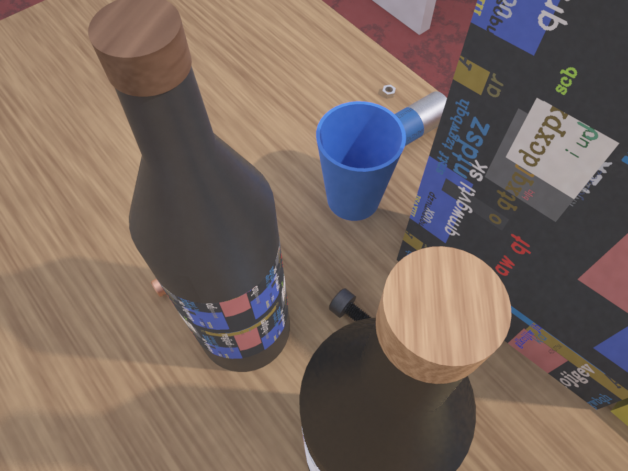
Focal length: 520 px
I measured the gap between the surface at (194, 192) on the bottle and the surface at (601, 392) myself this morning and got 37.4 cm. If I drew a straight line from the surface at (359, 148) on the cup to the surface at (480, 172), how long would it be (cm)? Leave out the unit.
20
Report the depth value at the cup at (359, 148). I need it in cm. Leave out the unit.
52.9
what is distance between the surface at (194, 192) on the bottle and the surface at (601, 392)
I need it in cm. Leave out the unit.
37.4
